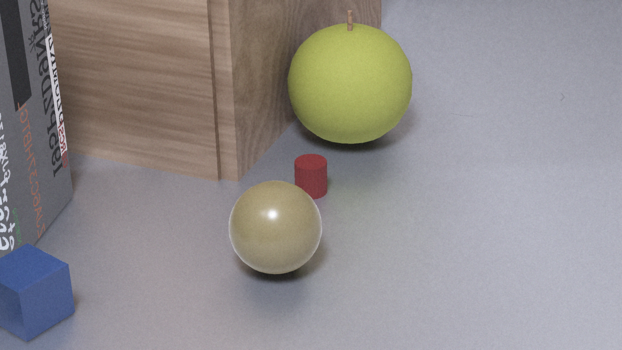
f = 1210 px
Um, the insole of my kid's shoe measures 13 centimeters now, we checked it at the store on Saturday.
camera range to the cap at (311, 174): 56.6 centimeters
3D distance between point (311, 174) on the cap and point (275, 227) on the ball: 7.6 centimeters
